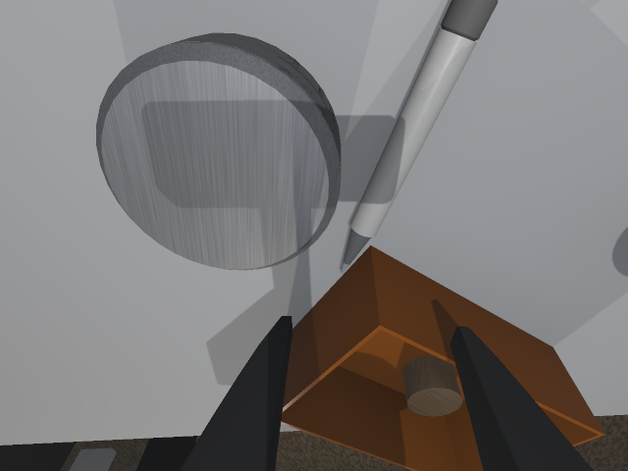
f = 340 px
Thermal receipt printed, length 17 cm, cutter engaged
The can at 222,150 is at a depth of 11 cm.
